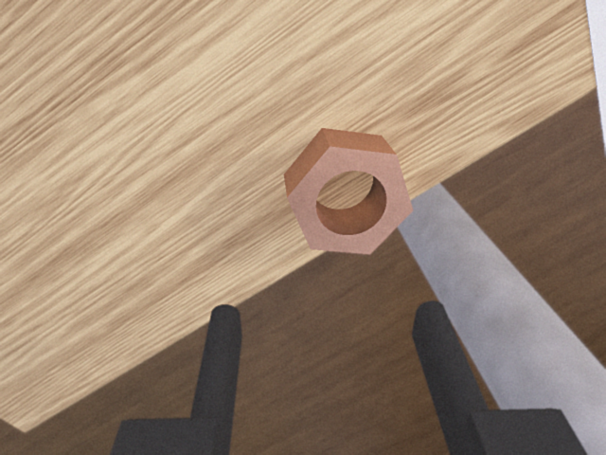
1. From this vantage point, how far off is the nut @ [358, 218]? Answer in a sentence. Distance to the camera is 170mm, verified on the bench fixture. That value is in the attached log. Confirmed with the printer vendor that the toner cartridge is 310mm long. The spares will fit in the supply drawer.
Relative to the camera, the nut @ [358, 218] sits at a depth of 170mm.
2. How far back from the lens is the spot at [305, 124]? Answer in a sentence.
The distance from the camera to the spot at [305, 124] is 161mm.
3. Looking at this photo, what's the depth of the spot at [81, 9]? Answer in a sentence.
The depth of the spot at [81, 9] is 137mm.
